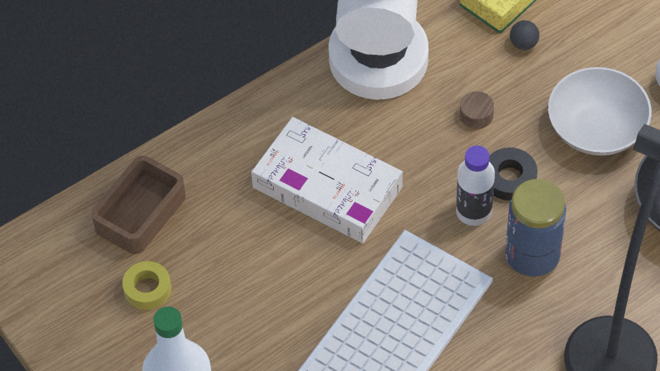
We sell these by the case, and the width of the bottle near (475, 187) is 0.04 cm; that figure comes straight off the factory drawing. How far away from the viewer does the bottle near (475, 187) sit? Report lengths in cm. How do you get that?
0.04 cm can't be right, so I'll go by the picture.
Physical size ≈ 4.5 cm
Opposite edges: (457, 184), (494, 186)
Apparent size = √((494 - 457)² + (186 - 184)²) = 37 px
Focal length ≈ 2200 px
Distance from the camera = focal length · physical size / apparent size = 2200 · 4.5 / 37 = 267.6 cm
